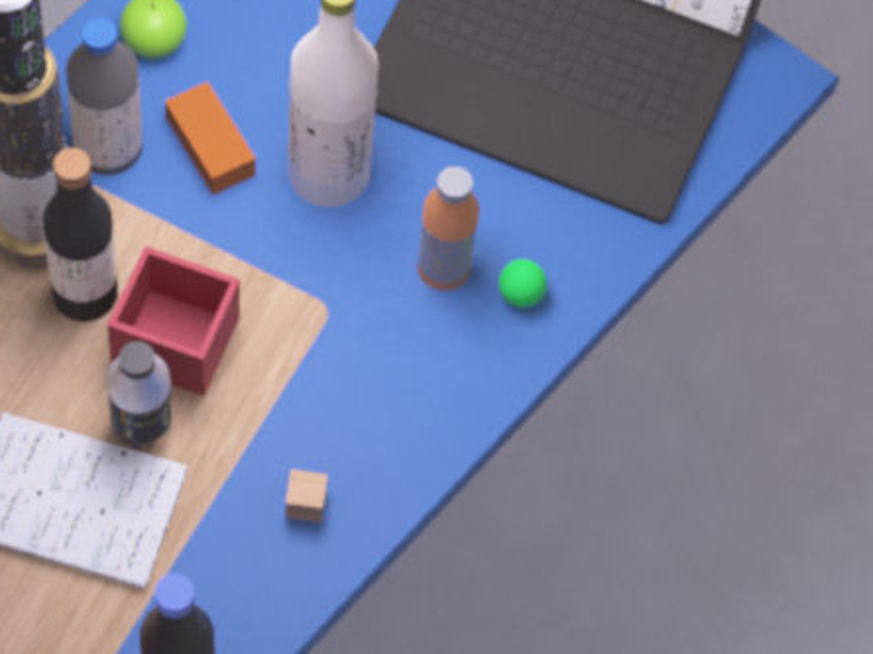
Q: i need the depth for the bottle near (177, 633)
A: 2.22 meters
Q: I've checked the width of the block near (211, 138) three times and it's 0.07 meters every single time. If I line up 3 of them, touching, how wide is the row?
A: 0.21 meters
